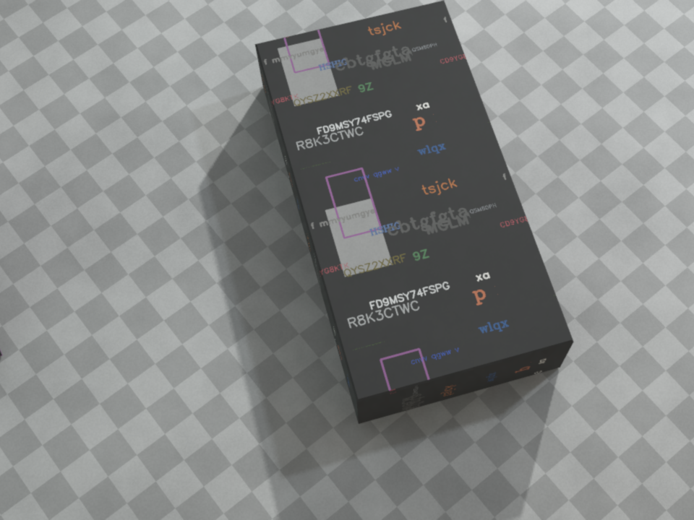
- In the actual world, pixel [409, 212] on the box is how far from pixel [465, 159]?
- approx. 3.5 cm
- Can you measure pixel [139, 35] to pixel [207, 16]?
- approx. 3.4 cm
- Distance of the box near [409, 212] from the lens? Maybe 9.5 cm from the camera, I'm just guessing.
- approx. 43 cm
